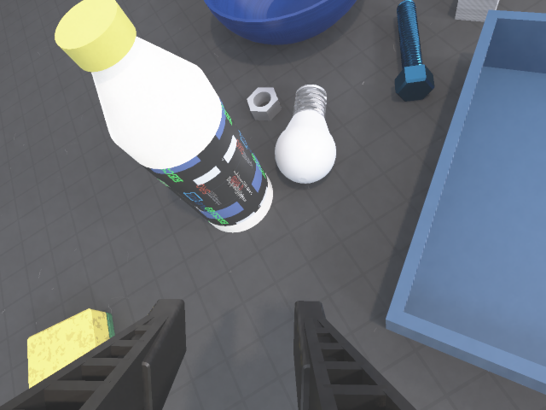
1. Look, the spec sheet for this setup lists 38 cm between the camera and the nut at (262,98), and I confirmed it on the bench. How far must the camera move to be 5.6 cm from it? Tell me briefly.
It works out to 32.4 cm.
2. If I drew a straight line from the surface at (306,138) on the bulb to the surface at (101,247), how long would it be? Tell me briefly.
23.1 cm
